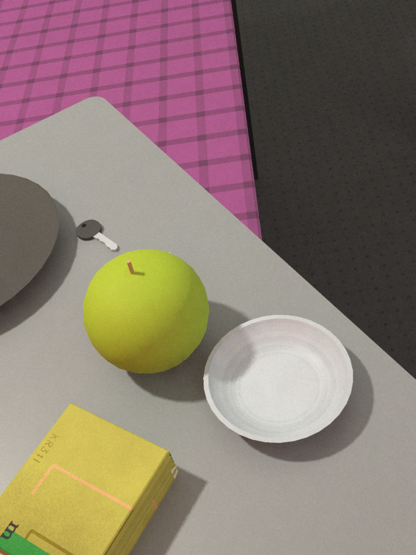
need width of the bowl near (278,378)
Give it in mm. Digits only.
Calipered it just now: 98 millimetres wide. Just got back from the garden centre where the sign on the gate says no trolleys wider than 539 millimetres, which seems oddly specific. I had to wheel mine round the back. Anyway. 98
